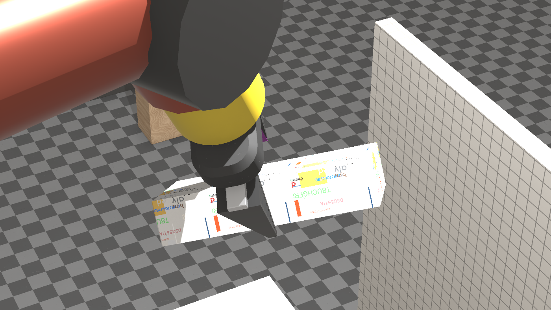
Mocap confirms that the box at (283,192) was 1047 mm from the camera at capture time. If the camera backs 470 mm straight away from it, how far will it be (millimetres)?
That comes to 1517 mm.
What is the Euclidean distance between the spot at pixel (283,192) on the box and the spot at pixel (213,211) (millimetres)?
Straight line: 69 mm.
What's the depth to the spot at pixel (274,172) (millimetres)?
Depth: 1076 mm.
